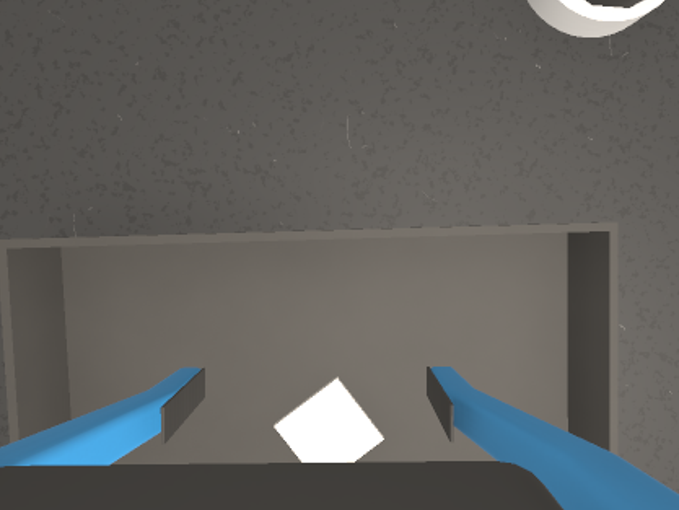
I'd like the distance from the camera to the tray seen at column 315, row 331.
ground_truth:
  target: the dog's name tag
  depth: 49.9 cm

It's about 21.7 cm away.

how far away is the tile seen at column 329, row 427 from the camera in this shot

About 21.8 cm from the camera.

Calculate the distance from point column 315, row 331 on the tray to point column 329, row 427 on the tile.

It's about 5.6 cm.

